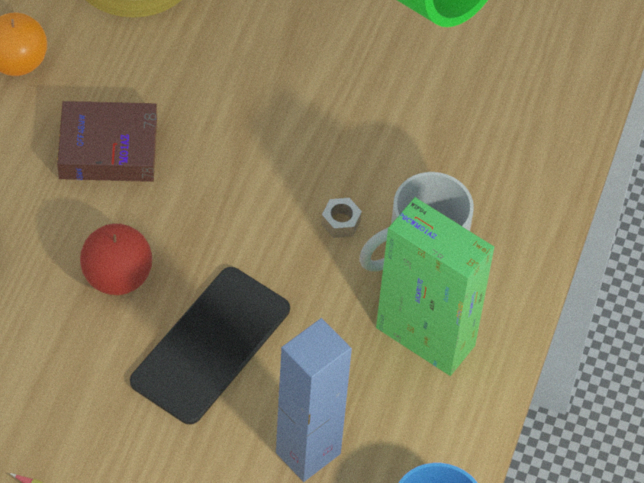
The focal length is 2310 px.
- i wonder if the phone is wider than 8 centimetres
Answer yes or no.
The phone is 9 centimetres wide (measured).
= Yes.
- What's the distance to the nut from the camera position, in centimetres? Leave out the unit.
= 260
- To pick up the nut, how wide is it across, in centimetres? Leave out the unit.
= 4
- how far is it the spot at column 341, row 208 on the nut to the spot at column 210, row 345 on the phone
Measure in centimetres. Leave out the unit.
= 23
